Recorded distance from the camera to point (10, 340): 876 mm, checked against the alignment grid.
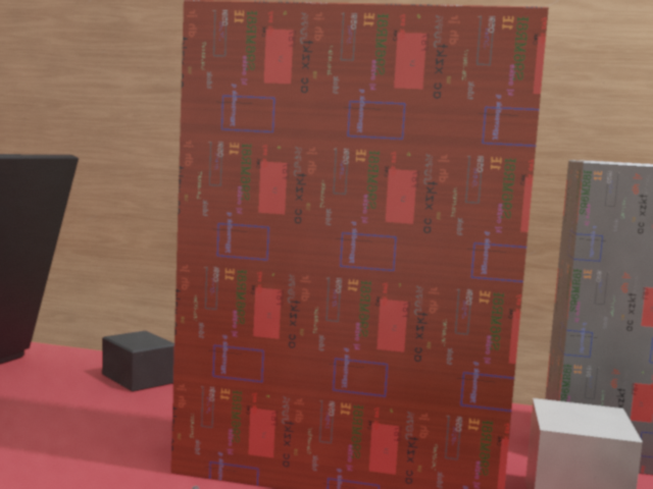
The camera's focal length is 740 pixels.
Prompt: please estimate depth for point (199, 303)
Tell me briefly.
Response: The camera is 595 mm from point (199, 303).

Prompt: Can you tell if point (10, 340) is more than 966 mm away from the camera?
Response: no

